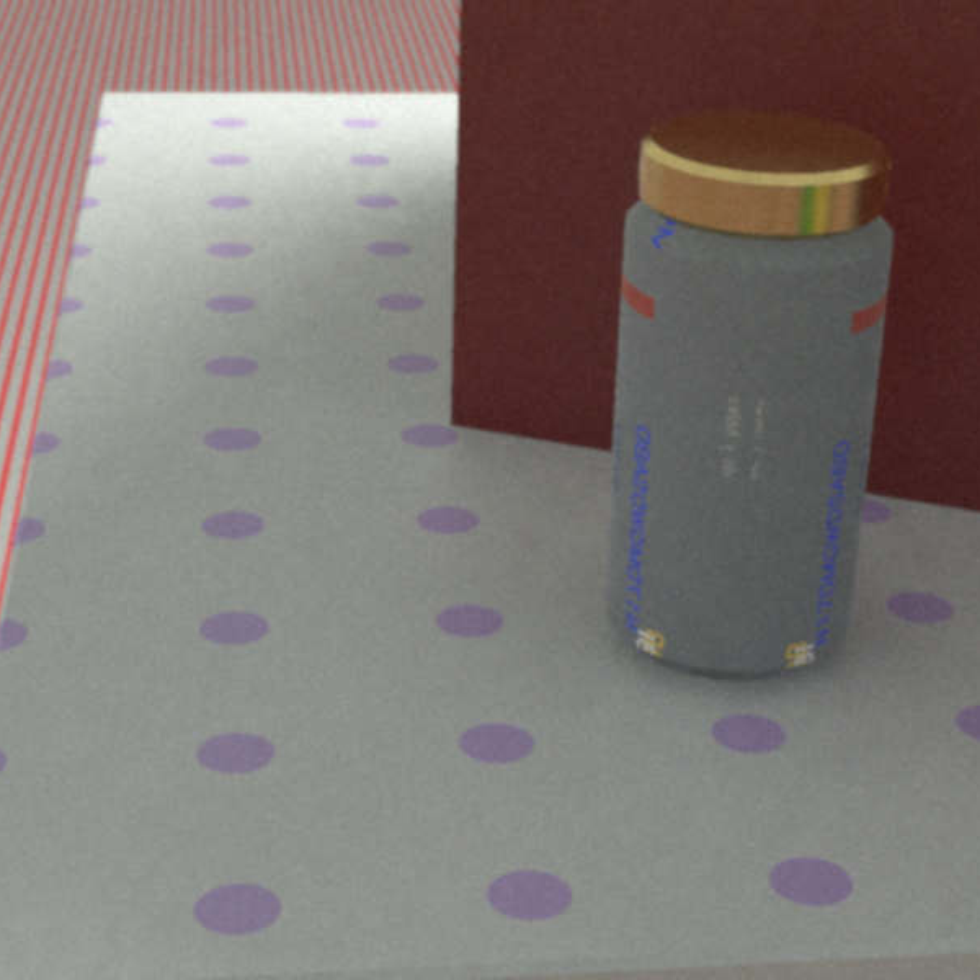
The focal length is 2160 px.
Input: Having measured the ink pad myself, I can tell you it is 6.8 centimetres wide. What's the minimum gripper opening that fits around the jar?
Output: It measures about 6 centimetres.
